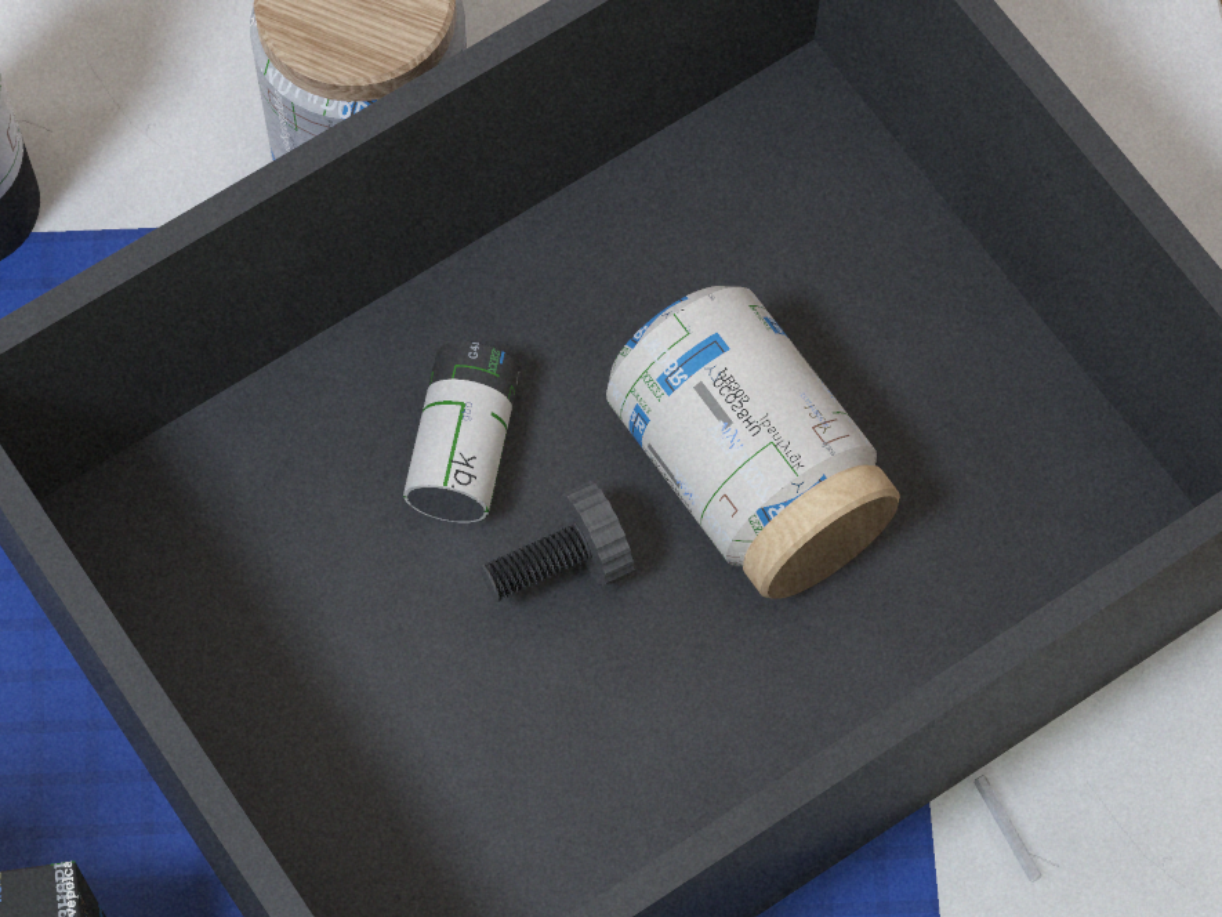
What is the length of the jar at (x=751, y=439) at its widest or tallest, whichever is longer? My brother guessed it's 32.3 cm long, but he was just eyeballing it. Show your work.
Distance from the camera ≈ 105.7 cm
Edge pixels: (657, 314), (844, 564)
Span in pixels = sqrt((844 - 657)^2 + (564 - 314)^2) = 312 px
Focal length ≈ 2850 px
True span = distance from the camera * span in pixels / focal length = 105.7 * 312 / 2850 = 11.6 cm
